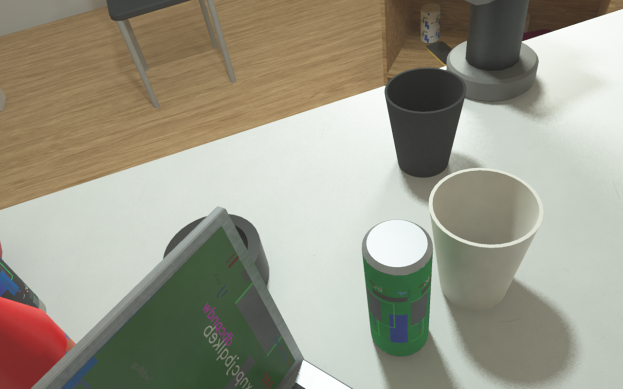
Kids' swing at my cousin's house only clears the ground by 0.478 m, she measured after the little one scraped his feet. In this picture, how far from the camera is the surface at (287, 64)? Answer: about 2.443 m
